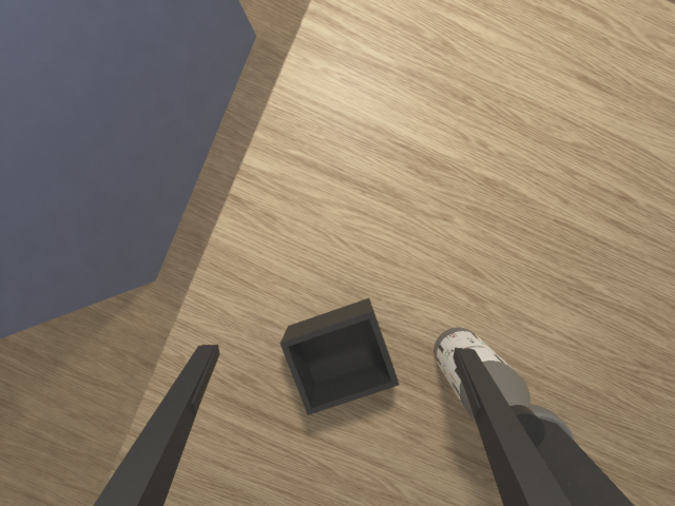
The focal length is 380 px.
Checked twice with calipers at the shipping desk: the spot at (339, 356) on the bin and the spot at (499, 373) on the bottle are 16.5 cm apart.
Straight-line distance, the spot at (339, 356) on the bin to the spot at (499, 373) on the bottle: 16.5 cm.
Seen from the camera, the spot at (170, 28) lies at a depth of 65 cm.
